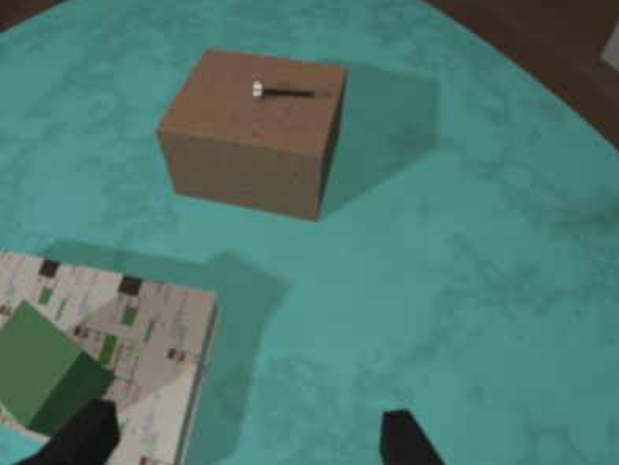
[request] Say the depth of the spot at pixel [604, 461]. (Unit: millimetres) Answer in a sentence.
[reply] Seen from the camera, the spot at pixel [604, 461] lies at a depth of 251 millimetres.
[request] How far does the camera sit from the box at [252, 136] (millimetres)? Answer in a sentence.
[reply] The distance from the camera to the box at [252, 136] is 293 millimetres.
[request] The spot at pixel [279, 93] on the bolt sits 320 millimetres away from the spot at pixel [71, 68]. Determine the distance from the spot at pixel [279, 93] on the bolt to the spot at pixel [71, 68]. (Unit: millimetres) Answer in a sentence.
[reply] The Euclidean distance from the spot at pixel [279, 93] on the bolt to the spot at pixel [71, 68] measures 320 millimetres.
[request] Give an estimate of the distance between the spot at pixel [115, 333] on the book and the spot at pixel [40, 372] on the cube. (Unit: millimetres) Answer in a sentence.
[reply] The distance from the spot at pixel [115, 333] on the book to the spot at pixel [40, 372] on the cube is 72 millimetres.
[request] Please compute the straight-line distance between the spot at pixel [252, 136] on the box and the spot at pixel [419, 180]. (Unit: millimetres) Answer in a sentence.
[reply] The distance from the spot at pixel [252, 136] on the box to the spot at pixel [419, 180] is 160 millimetres.
